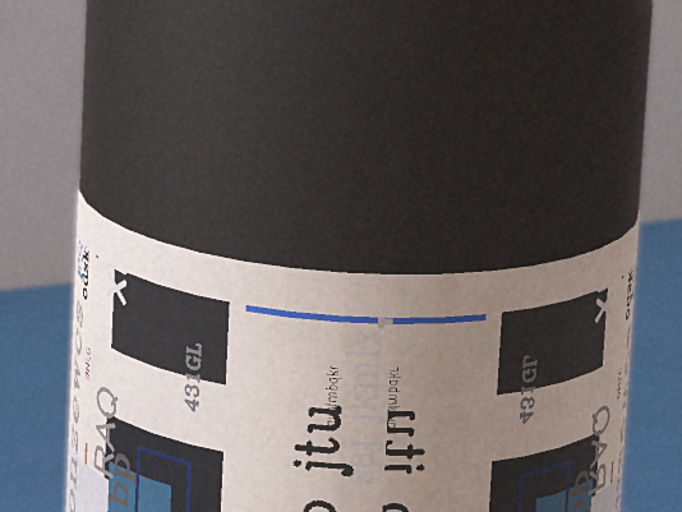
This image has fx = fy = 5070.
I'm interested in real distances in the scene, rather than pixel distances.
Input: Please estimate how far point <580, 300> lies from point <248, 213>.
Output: 3.7 centimeters.
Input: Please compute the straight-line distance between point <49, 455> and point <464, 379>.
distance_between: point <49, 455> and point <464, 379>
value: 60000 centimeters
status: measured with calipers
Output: I think there's been a mix-up: it looks like 348.8 centimeters, not 60000 centimeters.
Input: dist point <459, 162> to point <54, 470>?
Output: 346.1 centimeters.
